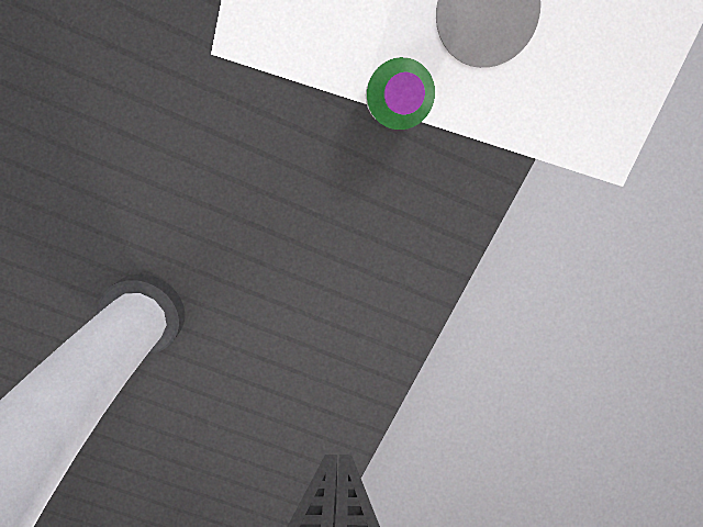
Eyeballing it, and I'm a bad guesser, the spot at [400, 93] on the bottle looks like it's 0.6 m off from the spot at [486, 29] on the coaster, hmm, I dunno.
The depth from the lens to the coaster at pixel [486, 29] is 0.445 m.
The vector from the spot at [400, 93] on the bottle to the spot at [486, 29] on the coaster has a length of 0.154 m.
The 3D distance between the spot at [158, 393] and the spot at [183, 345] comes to 0.077 m.
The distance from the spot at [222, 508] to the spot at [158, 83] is 0.532 m.
